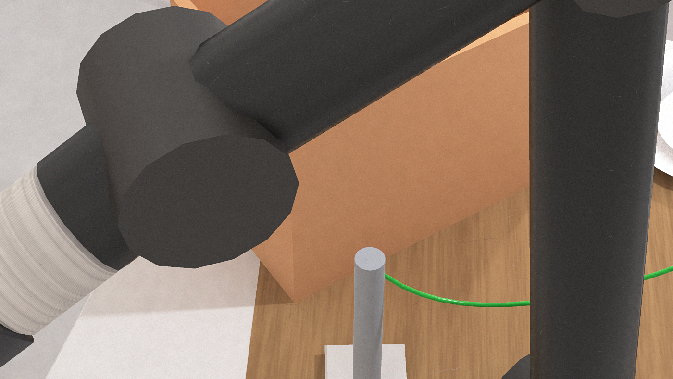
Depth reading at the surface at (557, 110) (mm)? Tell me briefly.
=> It's about 794 mm away.
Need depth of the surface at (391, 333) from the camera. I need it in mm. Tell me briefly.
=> I'd say 1311 mm.
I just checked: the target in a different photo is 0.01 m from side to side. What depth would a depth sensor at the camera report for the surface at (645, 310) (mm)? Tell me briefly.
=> 1329 mm, roughly.
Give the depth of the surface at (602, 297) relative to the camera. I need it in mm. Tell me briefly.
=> The camera is 905 mm from the surface at (602, 297).
